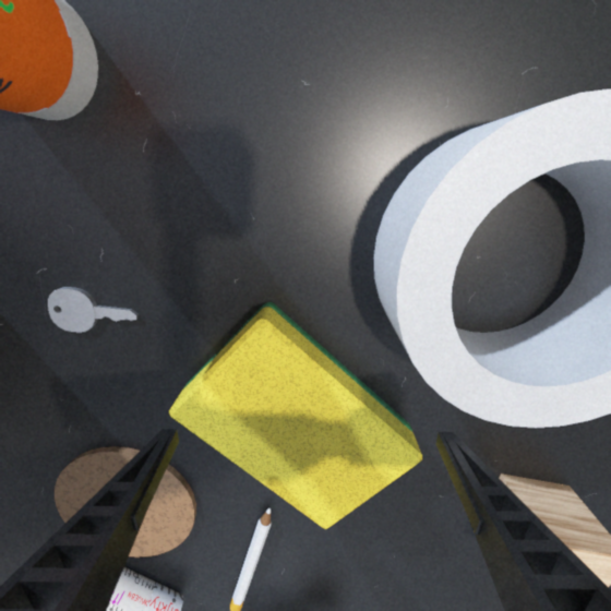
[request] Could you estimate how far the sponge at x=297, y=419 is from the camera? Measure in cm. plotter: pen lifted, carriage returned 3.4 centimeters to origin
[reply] ~16 centimeters
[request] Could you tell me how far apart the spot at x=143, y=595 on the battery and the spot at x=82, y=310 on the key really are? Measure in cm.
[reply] ~19 centimeters
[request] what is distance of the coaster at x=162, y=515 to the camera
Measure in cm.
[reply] ~21.2 centimeters
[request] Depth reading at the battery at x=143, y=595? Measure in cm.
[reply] ~22.1 centimeters
